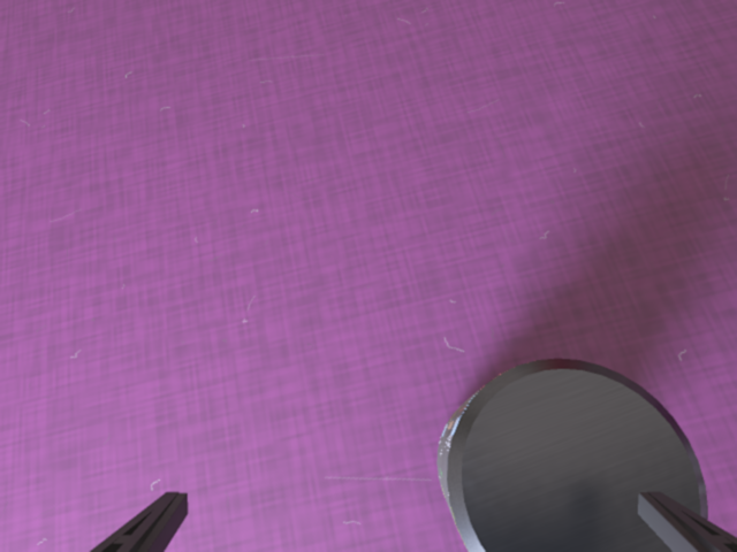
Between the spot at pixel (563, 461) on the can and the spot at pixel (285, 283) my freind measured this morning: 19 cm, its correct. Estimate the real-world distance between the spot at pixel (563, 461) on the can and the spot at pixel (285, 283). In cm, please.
19 centimeters
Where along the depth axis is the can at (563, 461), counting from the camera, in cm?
About 13.9 centimeters
